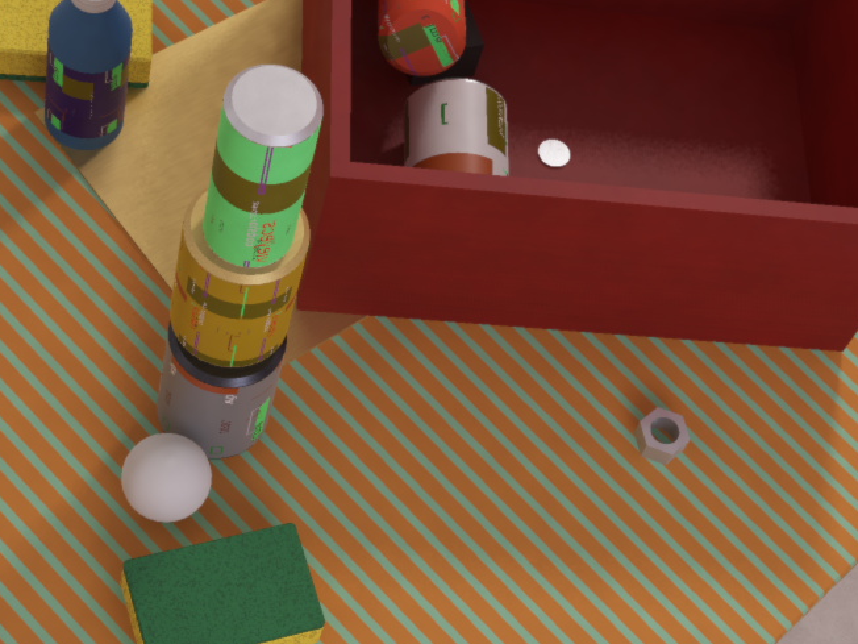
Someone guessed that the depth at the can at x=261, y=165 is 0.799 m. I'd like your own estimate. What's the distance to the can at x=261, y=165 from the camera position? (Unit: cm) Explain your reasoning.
Actual size ≈ 5.2 cm
Edges: (213, 158), (308, 174)
Size in the image = sqrt((308 - 213)^2 + (174 - 158)^2) = 96 px
Focal length ≈ 2160 px
Distance from the camera = focal length * actual size / size in the image = 2160 * 5.2 / 96 = 117.0 cm
